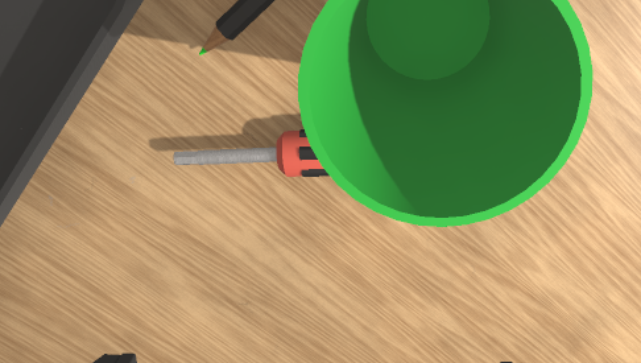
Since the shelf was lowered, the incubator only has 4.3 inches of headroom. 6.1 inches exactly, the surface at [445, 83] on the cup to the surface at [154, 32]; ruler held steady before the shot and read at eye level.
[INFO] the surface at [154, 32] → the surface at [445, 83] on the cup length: 6.1 inches
